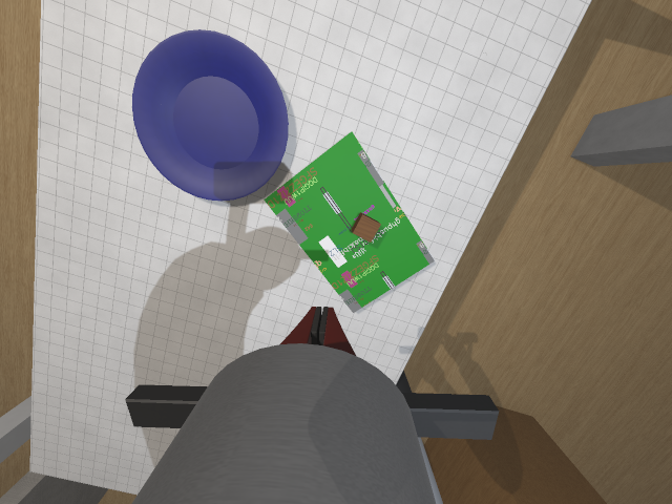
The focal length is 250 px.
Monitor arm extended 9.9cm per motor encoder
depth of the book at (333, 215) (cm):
36.7
